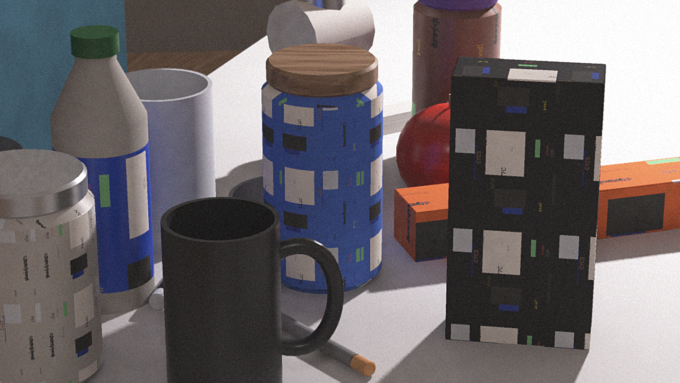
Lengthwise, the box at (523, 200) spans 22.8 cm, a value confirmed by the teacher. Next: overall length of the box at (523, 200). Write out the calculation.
True size ≈ 22.8 cm (your figure)
No estimate is needed, so the answer is 22.8 cm.
